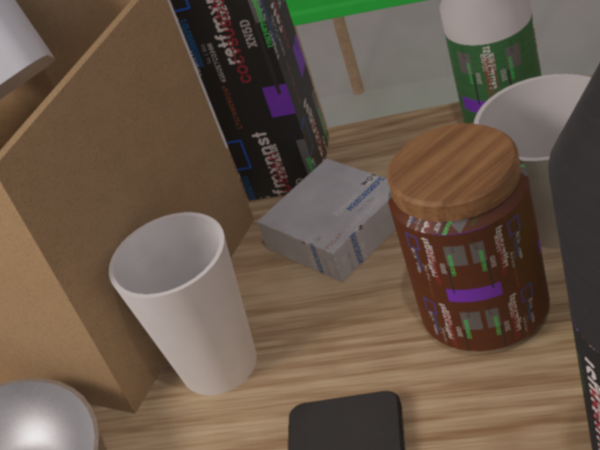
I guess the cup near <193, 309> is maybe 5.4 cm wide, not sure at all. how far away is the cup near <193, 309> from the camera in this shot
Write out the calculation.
True span ≈ 6.7 cm
Opposite edges: (138, 319), (239, 292)
Span in pixels = √((239 - 138)² + (319 - 292)²) = 105 px
Focal length ≈ 1030 px
Distance = focal length × true span / span in pixels = 1030 × 6.7 / 105 = 65.7 cm
